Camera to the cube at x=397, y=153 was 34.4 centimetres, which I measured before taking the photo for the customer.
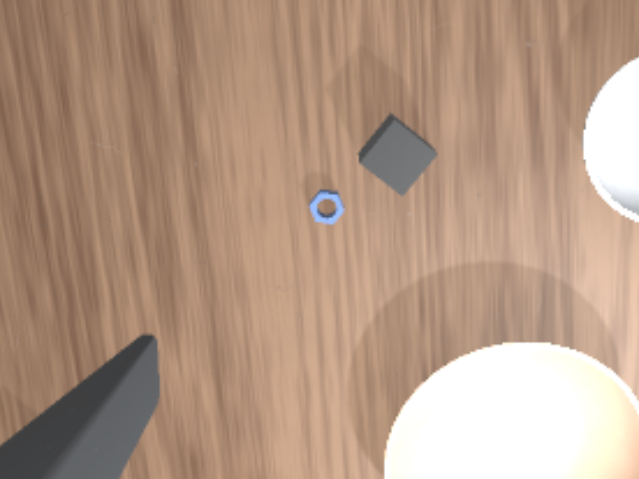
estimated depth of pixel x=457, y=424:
41.4 centimetres
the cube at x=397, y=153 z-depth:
34.4 centimetres
